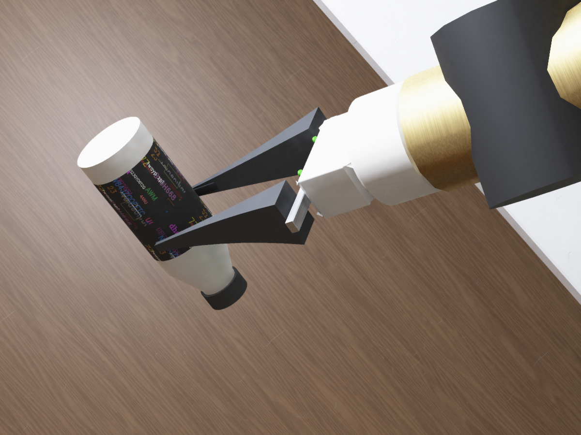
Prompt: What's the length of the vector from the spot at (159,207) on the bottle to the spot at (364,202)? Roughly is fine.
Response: 15 centimeters

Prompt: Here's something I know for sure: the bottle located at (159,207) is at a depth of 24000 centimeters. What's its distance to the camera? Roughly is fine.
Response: I think there's been a mix-up: it looks like 88 centimeters, not 24000 centimeters.

